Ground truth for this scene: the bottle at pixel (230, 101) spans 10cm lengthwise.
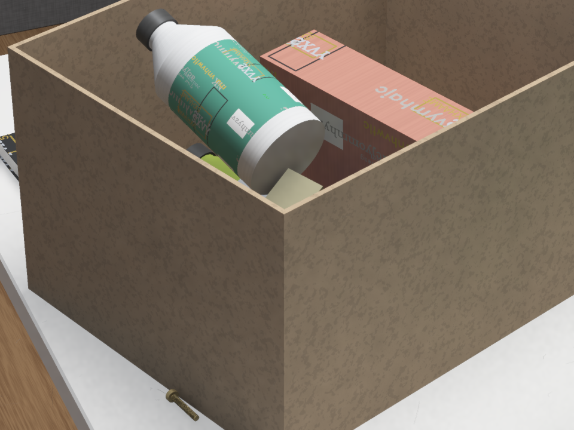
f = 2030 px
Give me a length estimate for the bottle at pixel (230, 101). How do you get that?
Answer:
Real size = 10.0 cm, as given
So the length is 10.0 cm.
